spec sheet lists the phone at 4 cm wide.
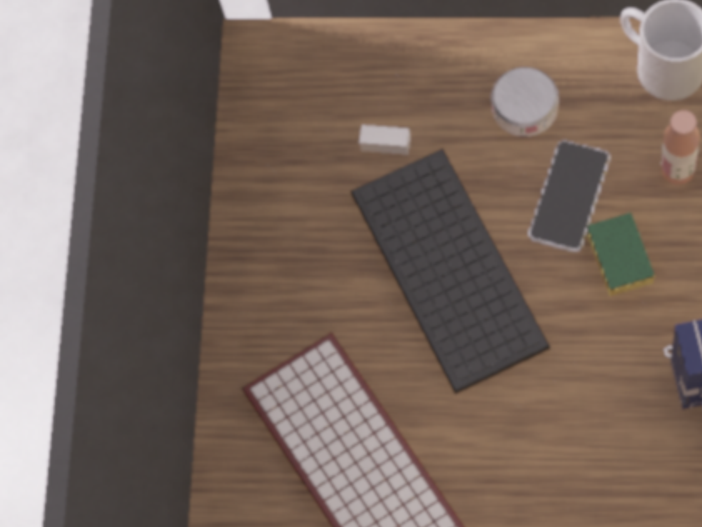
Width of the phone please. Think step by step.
Real size ~ 4.0 cm, as given
So the width is 4.0 cm.
